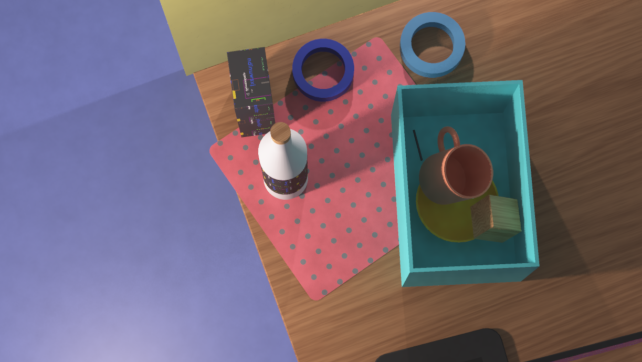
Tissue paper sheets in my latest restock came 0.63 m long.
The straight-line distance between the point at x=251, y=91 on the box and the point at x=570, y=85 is 0.58 m.
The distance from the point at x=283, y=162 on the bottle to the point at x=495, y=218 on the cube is 0.36 m.
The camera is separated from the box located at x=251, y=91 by 1.85 m.
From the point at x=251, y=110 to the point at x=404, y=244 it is 0.32 m.
